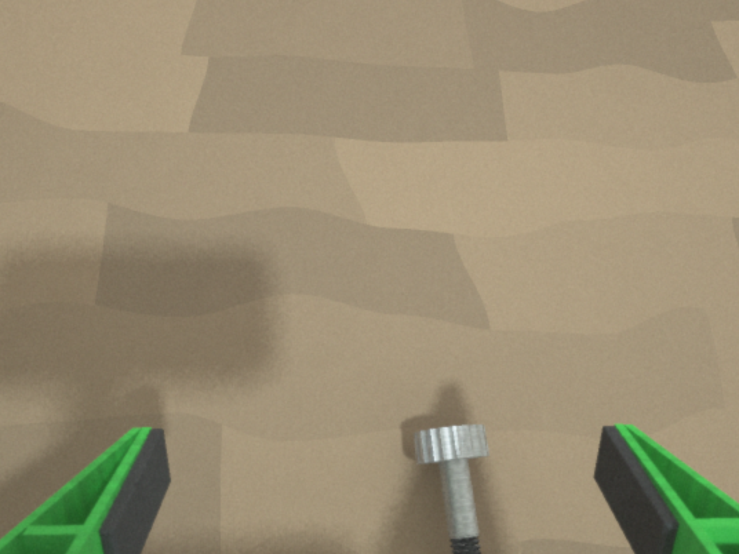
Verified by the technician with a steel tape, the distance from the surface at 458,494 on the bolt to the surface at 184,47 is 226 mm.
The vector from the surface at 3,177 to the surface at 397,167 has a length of 164 mm.
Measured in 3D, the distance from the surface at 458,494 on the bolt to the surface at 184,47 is 226 mm.
